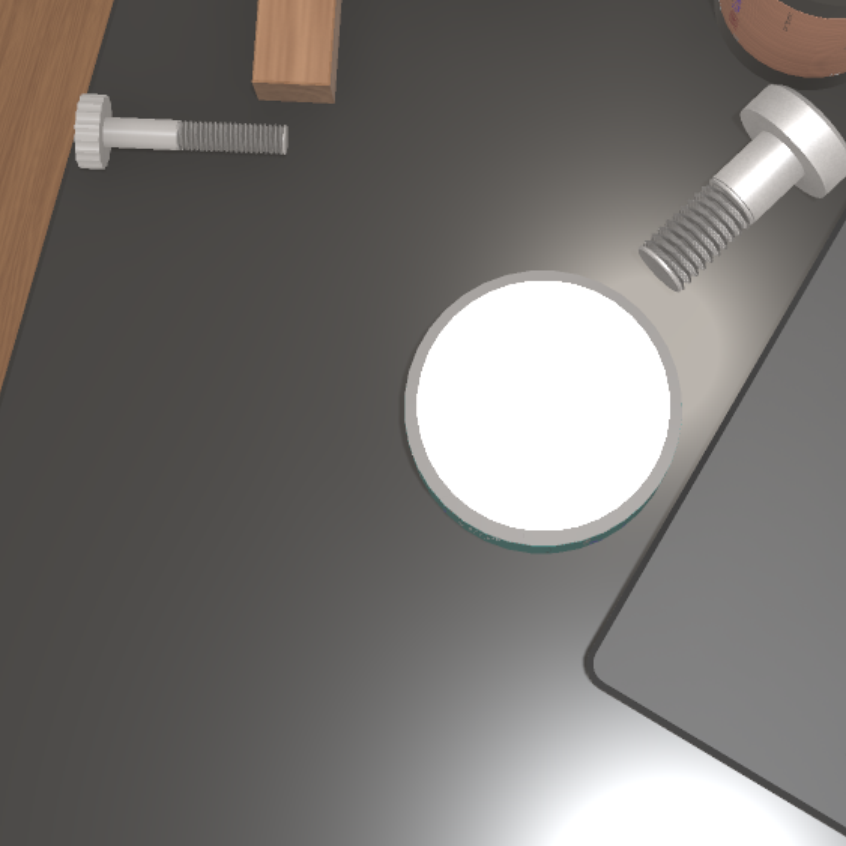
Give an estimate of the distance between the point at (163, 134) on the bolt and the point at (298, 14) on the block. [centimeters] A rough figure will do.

6cm

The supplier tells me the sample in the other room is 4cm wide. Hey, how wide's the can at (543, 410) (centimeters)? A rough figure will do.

8cm

